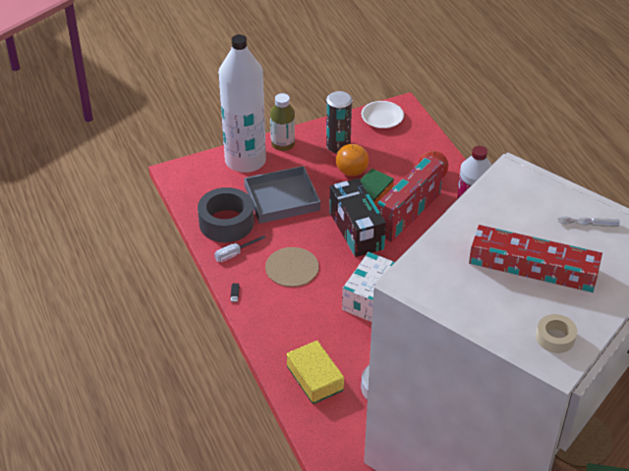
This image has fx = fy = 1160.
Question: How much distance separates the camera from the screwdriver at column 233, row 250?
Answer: about 2.27 metres

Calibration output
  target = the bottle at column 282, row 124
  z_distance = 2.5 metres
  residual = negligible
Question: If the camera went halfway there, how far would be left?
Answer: 1.25 metres

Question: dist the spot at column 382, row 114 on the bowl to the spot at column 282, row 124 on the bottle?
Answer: about 0.27 metres

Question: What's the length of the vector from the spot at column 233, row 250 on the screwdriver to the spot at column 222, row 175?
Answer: about 0.25 metres

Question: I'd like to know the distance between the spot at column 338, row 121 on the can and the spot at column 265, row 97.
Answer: about 1.34 metres

